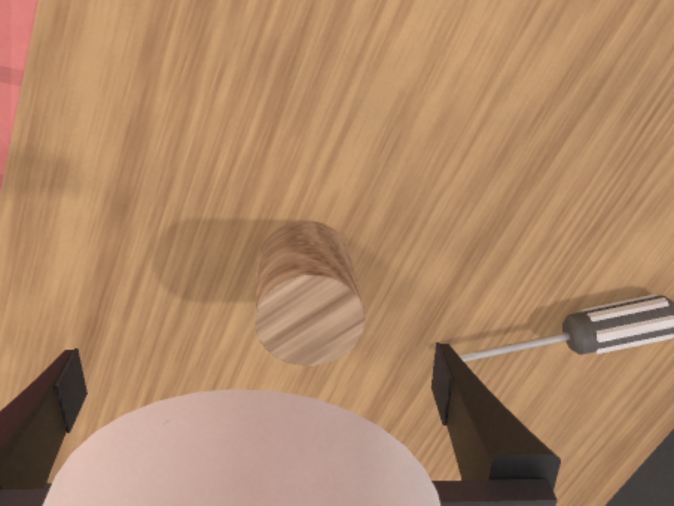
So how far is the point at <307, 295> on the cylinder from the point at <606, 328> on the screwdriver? 0.158 metres.
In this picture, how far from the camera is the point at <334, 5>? 0.236 metres.
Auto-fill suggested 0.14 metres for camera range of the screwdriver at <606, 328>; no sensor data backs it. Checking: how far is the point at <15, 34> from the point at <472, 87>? 0.187 metres.
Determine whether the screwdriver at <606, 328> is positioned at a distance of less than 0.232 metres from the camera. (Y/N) N.
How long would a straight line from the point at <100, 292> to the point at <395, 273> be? 0.145 metres.
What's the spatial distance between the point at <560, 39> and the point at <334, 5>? 0.095 metres.
